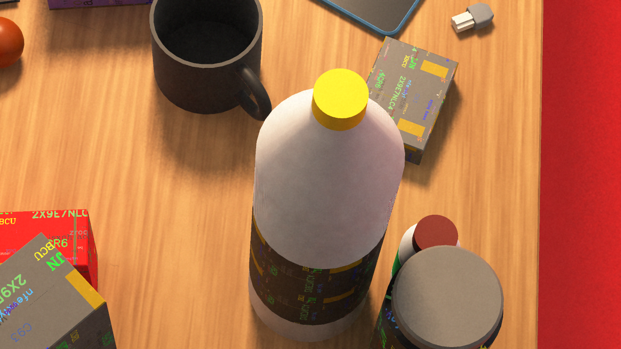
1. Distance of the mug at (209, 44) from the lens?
112.5 cm
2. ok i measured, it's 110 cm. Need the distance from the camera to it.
110 cm
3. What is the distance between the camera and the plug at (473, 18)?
111.5 cm
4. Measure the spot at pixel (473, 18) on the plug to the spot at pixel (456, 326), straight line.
32.7 cm
